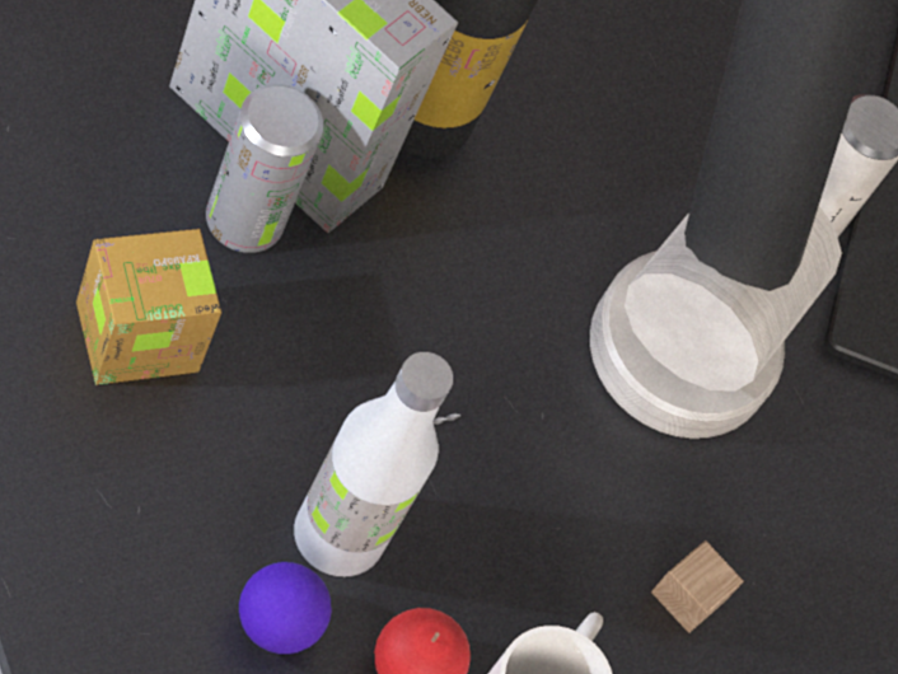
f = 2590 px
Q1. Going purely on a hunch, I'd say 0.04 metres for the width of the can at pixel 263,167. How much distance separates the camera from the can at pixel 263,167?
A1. Estimated at 1.64 metres.

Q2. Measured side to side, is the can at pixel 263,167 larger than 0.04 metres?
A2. Yes.

